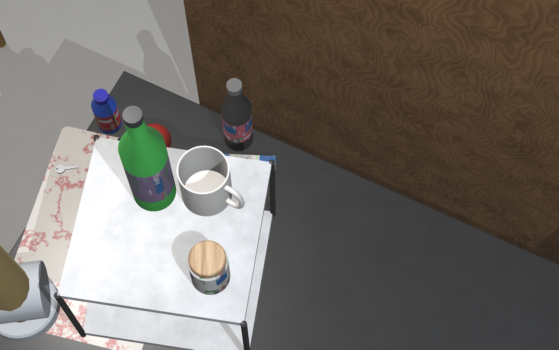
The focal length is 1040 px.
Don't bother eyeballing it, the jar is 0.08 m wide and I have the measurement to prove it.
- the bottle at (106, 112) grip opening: 0.06 m
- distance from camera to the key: 2.62 m
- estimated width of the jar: 0.08 m
